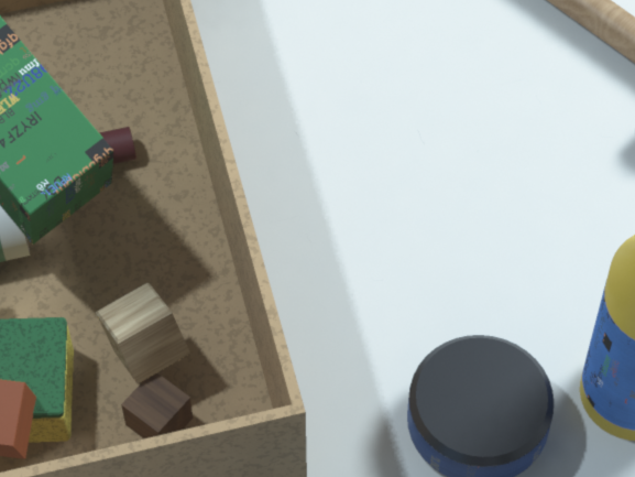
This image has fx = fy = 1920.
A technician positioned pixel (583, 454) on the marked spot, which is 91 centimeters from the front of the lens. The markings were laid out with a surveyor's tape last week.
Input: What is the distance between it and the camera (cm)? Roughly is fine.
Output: 91 centimeters
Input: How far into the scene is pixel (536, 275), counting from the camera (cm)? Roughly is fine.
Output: 96 centimeters
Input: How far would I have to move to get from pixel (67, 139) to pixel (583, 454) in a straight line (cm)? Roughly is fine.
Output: 28 centimeters
